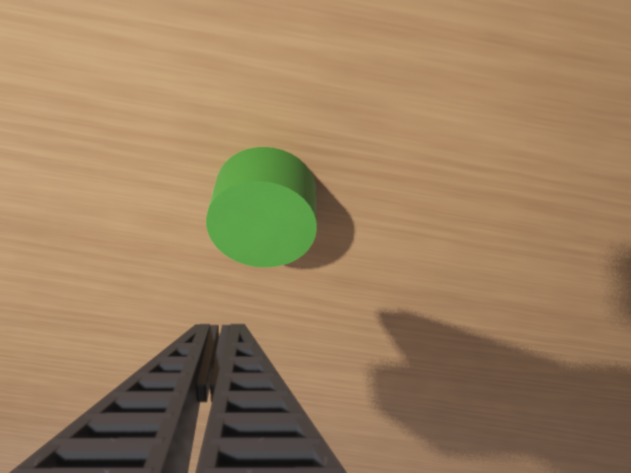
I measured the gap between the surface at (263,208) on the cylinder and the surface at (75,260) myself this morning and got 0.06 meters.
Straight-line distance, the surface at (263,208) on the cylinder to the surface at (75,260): 0.06 meters.
